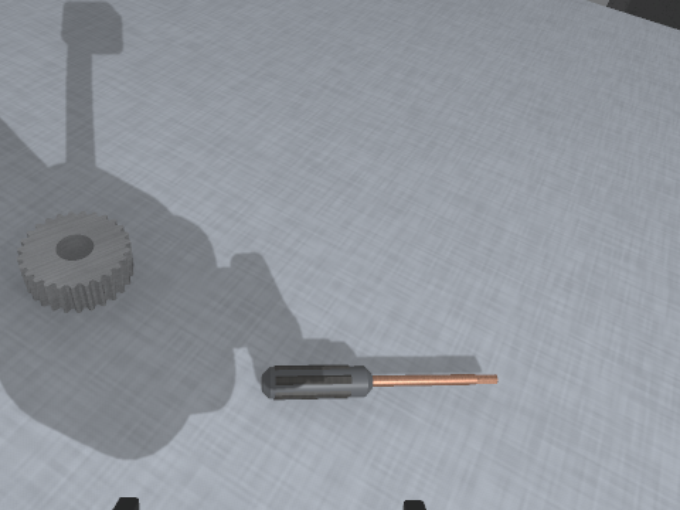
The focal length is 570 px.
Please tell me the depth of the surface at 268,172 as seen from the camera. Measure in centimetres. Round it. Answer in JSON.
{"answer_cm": 34}
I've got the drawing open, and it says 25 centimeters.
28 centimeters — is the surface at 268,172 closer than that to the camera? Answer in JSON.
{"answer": true}
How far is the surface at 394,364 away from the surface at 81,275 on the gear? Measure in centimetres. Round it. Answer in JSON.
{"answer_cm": 11}
